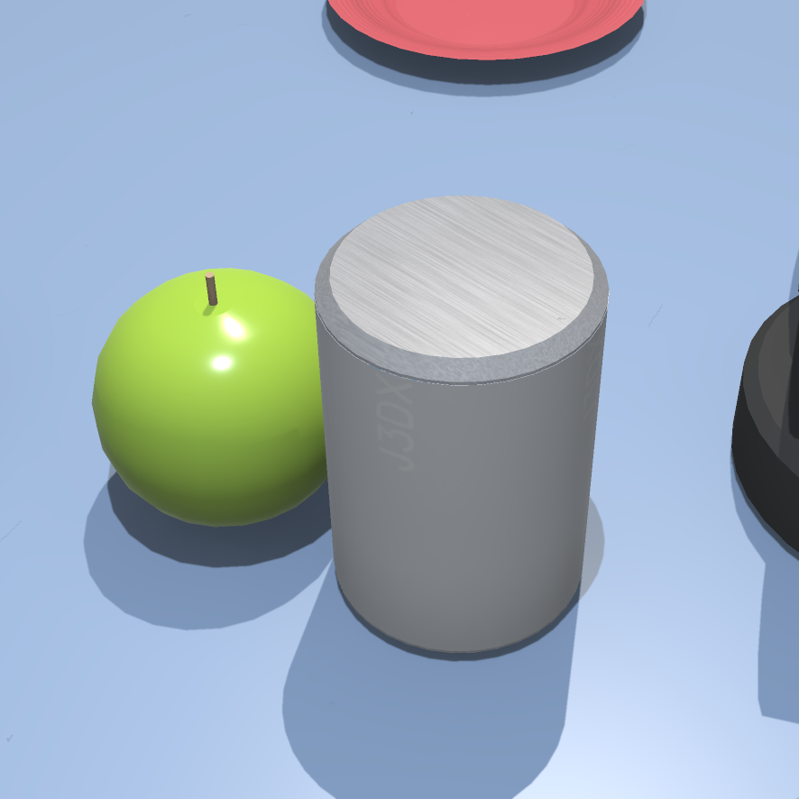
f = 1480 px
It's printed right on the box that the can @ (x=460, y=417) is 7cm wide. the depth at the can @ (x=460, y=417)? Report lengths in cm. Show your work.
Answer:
Actual span ≈ 7.0 cm (given)
Endpoints: (324, 424), (595, 424)
Apparent span = 595 - 324 = 271 px
Depth = focal length × actual span / apparent span = 1480 × 7.0 / 271 = 38.2 cm
